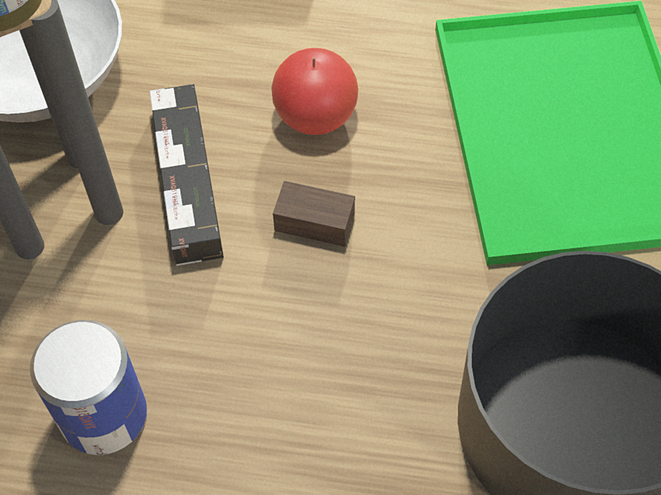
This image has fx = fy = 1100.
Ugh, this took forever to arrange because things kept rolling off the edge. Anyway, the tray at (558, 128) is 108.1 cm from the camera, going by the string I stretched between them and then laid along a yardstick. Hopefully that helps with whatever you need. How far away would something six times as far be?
648.6 cm.

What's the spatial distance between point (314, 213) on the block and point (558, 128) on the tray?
Approx. 26.6 cm.

